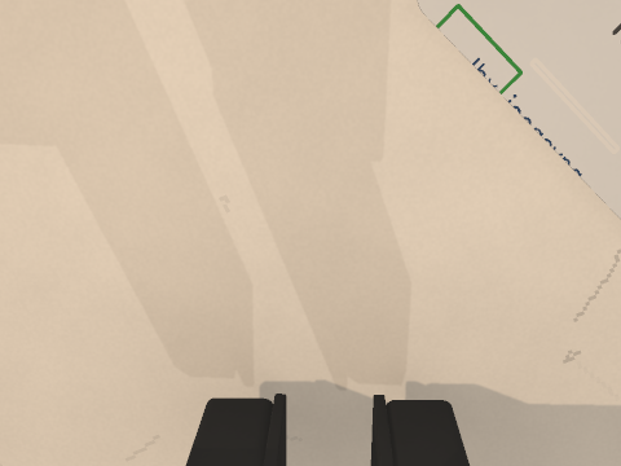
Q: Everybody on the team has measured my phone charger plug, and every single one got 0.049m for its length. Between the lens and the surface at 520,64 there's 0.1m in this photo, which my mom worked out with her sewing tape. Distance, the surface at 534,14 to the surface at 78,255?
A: Around 0.082m
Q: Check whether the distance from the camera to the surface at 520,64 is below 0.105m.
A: Yes
